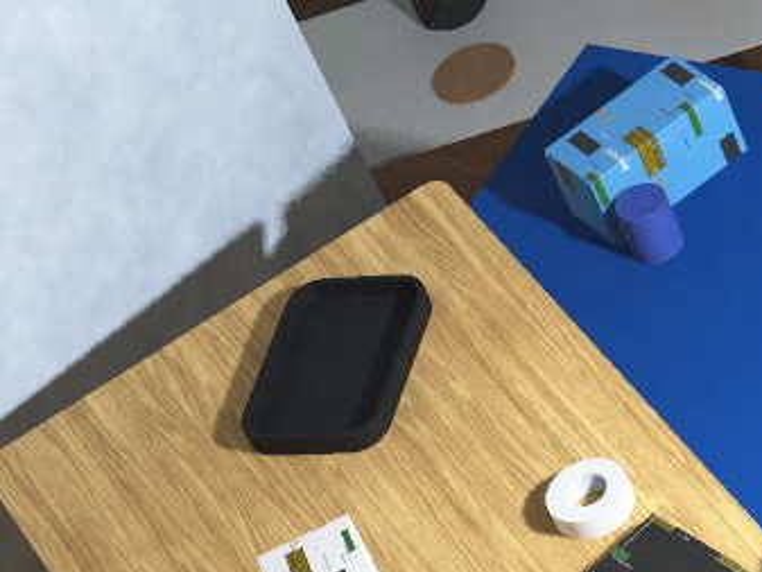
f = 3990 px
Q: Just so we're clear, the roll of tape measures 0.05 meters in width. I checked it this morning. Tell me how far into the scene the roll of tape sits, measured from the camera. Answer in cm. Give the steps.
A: True span = 5.0 cm (your figure)
Opposite edges: (553, 514), (628, 482)
Apparent span = sqrt((628 - 553)**2 + (514 - 482)**2) = 82 px
Depth = focal length * true span / apparent span = 3990 * 5.0 / 82 = 243.3 cm
